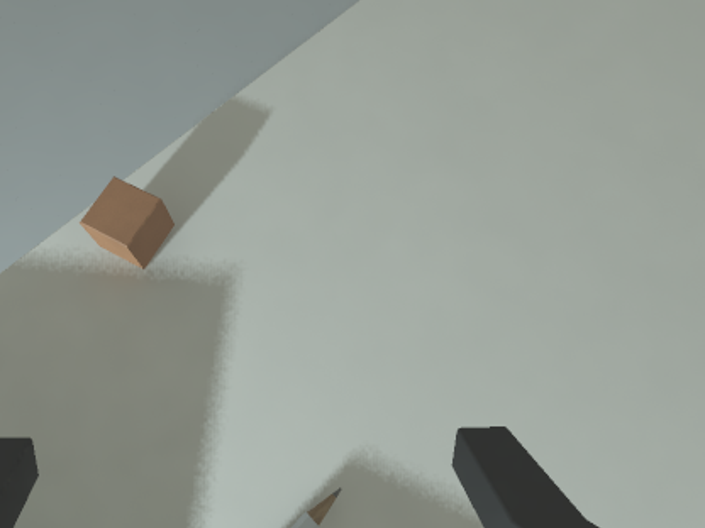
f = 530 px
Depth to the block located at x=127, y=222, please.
24.7 centimetres.
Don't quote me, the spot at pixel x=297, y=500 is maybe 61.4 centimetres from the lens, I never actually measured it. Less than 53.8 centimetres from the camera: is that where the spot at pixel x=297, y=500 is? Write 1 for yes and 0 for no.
1
